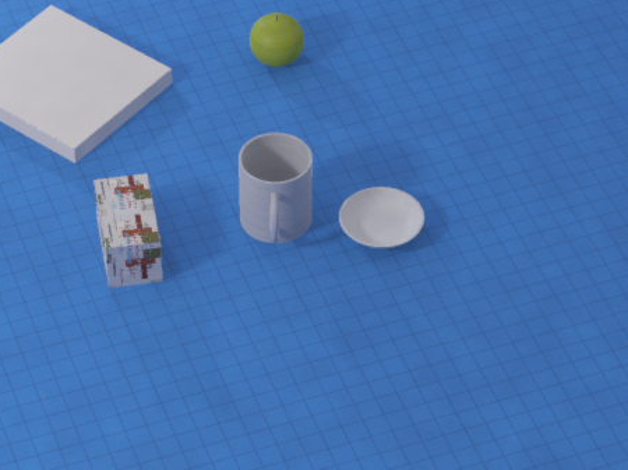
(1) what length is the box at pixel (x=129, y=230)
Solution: It comes to about 0.4 ft.
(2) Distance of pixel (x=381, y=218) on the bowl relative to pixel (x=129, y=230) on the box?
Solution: I get 1.1 ft.
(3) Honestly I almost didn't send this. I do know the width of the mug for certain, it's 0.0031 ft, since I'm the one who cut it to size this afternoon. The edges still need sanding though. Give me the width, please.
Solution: That 0.0031 ft doesn't fit this picture. I'd estimate 0.3 ft.
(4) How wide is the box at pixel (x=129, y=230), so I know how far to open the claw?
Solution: The box at pixel (x=129, y=230): about 0.2 ft.
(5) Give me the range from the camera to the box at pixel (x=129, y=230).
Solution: Somewhere near 11 ft.
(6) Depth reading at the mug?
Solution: Roughly 11 ft from the viewpoint.
